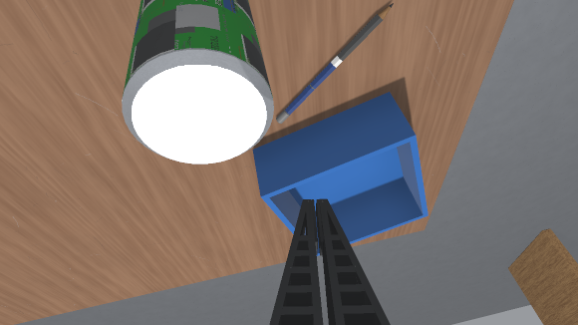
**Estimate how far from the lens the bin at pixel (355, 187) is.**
435 millimetres.

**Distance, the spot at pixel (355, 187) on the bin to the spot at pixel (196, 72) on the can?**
326 millimetres.

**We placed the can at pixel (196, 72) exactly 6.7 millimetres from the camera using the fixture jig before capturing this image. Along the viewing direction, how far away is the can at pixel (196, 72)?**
Roughly 139 millimetres. The 6.7 millimetres figure must have the wrong number or unit.

